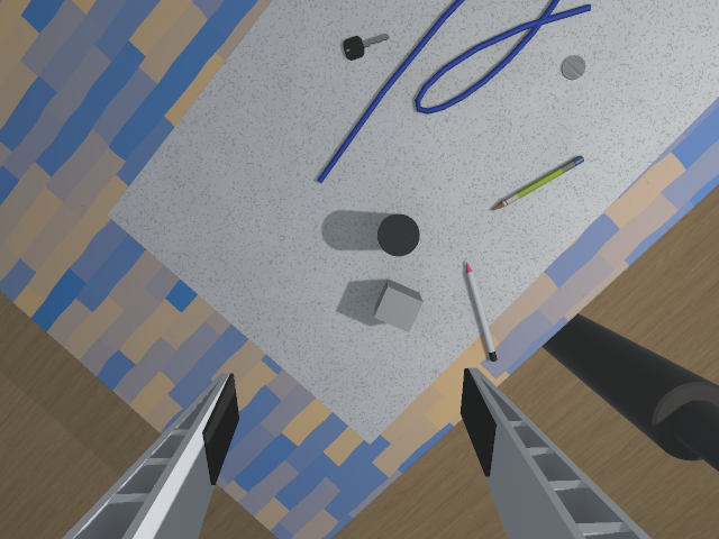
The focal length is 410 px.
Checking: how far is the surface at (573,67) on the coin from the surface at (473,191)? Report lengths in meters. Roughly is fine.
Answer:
0.15
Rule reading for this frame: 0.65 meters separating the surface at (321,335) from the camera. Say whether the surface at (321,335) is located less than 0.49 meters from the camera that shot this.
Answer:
No
